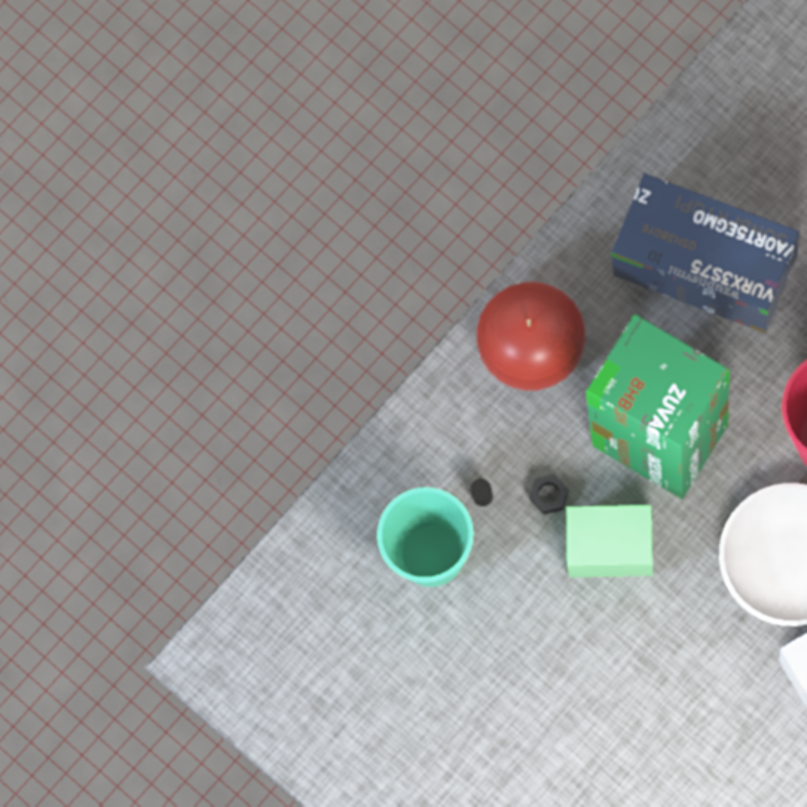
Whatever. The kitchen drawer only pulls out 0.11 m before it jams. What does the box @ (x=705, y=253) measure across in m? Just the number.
0.08
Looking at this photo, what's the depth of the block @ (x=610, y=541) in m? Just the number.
3.22
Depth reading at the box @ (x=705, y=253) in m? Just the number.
3.25
